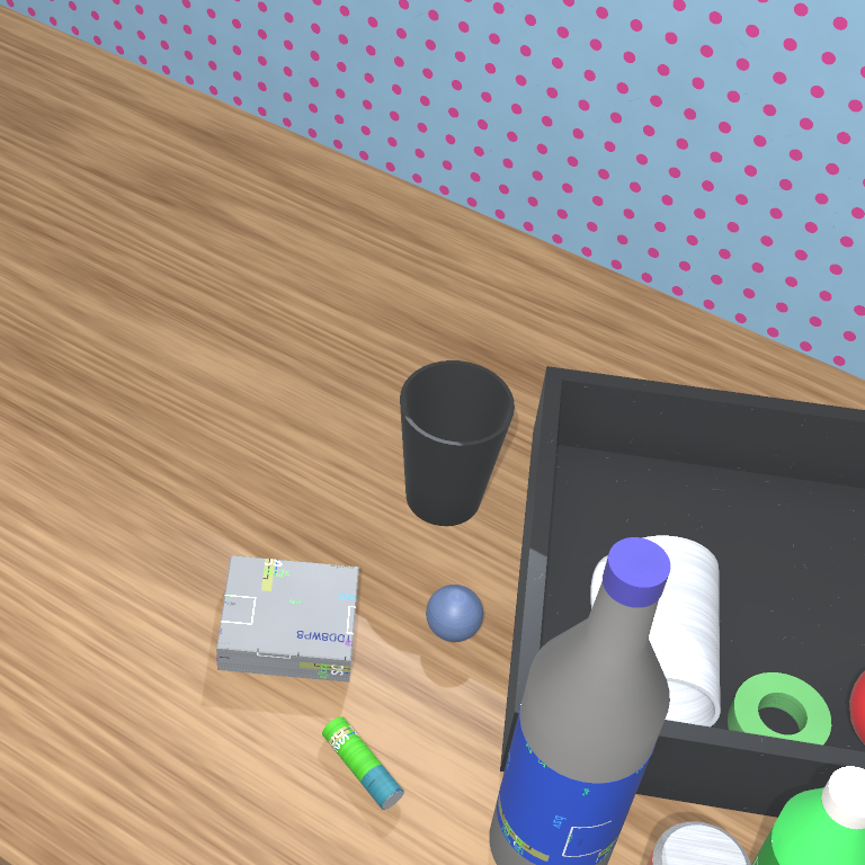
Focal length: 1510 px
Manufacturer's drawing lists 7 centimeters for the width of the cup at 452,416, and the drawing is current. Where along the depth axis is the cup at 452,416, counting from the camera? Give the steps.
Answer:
True span = 7.0 cm (your figure)
Edge pixels: (402, 443), (502, 443)
Apparent span = 502 - 402 = 100 px
Distance = focal length * true span / apparent span = 1510 * 7.0 / 100 = 105.7 cm
